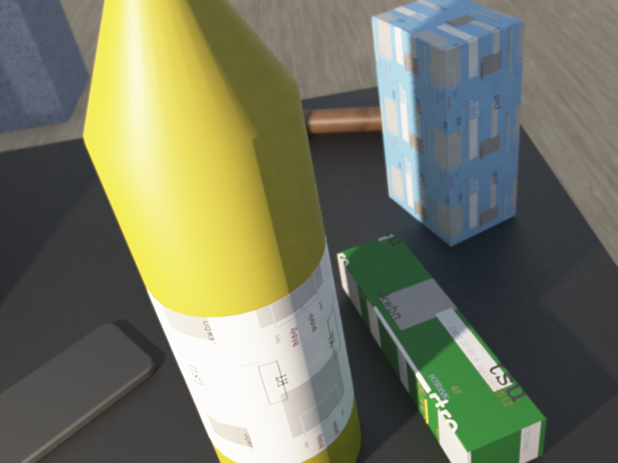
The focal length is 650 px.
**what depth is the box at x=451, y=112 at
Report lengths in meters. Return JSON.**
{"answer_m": 0.45}

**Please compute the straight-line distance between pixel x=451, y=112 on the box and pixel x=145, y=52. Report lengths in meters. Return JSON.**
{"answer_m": 0.276}

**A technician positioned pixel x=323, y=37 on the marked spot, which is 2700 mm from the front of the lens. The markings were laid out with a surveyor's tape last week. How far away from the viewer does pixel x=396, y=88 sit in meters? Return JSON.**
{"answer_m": 0.539}

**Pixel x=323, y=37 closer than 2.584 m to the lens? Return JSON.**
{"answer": false}

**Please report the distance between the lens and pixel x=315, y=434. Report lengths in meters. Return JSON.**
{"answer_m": 0.367}

